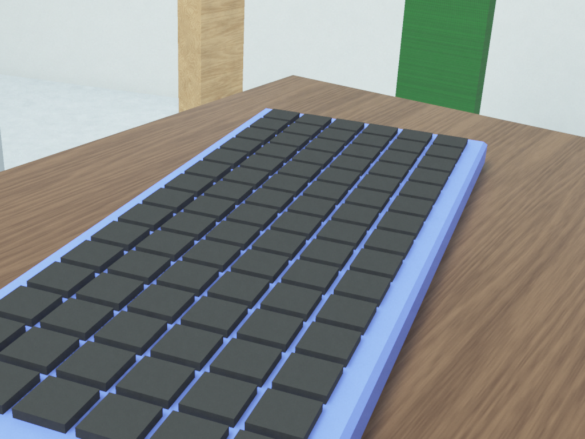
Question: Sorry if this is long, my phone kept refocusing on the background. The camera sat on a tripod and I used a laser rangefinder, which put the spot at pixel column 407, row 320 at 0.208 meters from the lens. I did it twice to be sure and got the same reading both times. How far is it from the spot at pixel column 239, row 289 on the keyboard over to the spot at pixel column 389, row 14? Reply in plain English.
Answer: I get 2.48 meters.

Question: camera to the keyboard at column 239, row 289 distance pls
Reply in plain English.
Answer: That's 0.207 meters.

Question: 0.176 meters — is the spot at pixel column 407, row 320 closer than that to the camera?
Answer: no

